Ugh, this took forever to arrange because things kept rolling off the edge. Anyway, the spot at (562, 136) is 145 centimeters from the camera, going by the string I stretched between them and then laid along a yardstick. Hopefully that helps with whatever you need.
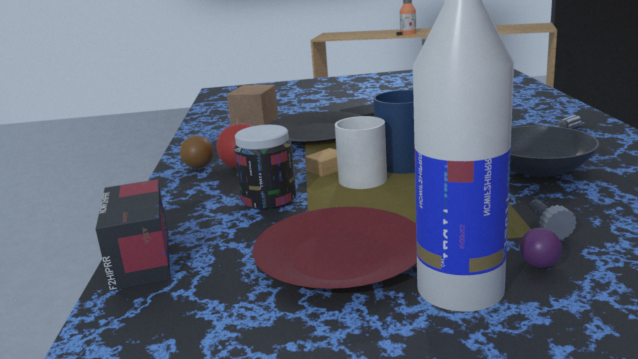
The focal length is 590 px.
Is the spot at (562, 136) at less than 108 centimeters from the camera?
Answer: no
